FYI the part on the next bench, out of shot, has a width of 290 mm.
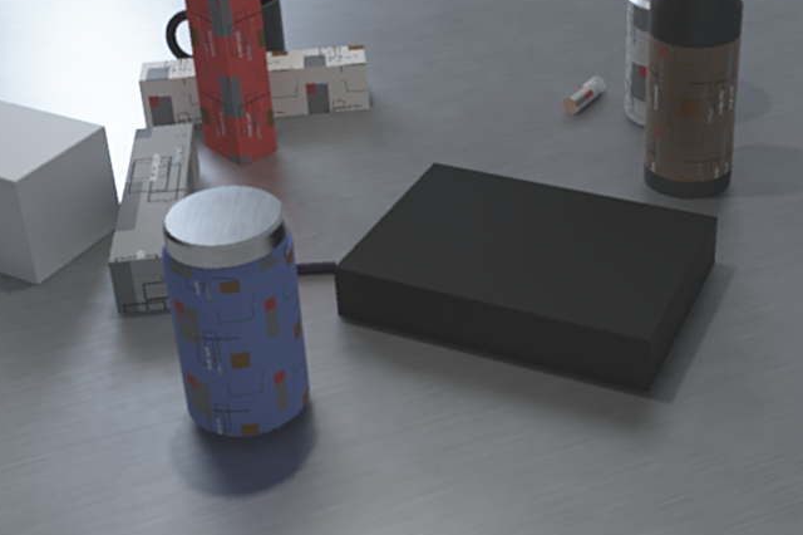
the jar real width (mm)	69
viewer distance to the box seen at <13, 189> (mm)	870
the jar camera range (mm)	712
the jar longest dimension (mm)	142
